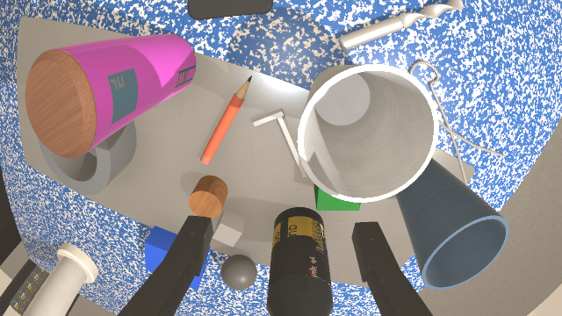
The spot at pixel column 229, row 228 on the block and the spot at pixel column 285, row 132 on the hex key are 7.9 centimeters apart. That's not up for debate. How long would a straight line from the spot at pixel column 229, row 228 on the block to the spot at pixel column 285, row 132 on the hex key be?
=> 7.9 centimeters.
